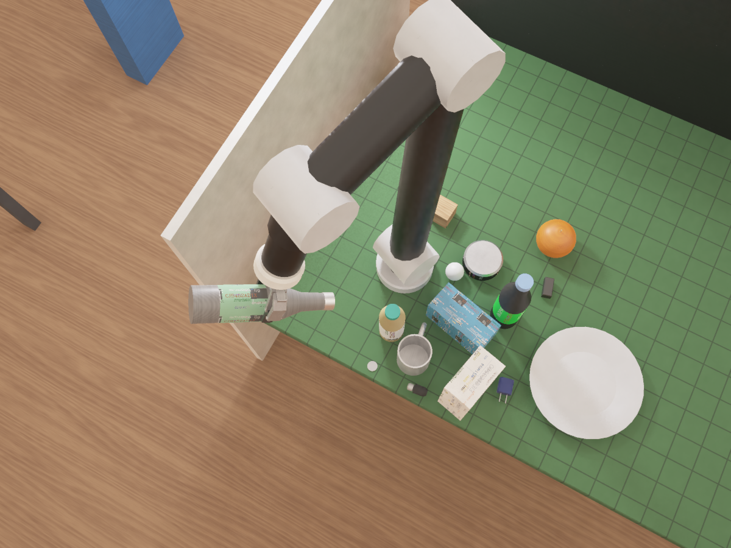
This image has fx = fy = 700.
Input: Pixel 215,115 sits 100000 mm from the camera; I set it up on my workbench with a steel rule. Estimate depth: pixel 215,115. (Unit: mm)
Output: I think there's been a mix-up: it looks like 2403 mm, not 100000 mm.
